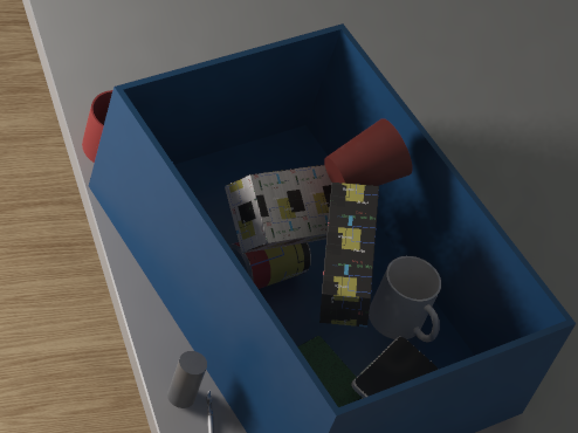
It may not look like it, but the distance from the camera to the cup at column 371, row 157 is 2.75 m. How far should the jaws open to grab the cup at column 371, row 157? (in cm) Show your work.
Depth = 275.0 cm (given)
Edge pixels: (343, 182), (403, 141)
Size in the image = √((403 − 343)² + (182 − 141)²) = 73 px
Focal length ≈ 1940 px
Physical size = depth × size in the image / focal length = 275.0 × 73 / 1940 = 10.3 cm
